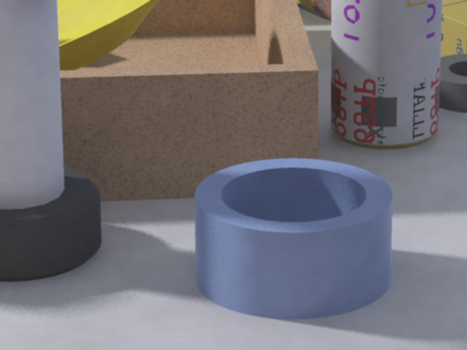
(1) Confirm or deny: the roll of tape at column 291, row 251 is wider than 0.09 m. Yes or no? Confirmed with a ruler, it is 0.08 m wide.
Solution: No
